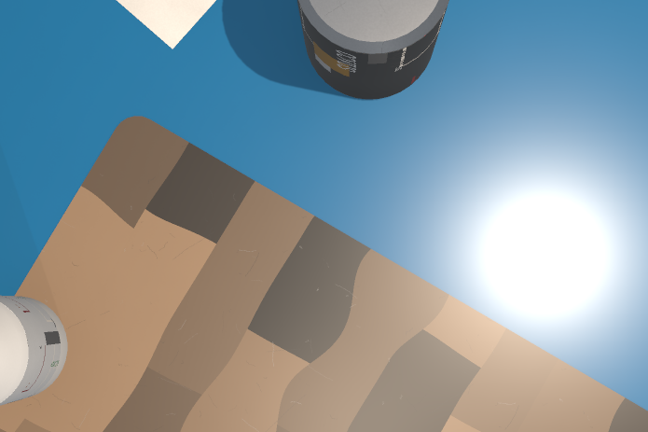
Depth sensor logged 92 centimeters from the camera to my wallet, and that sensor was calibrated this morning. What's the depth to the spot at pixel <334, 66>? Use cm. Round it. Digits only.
56
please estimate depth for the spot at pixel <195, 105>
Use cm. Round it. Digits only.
63
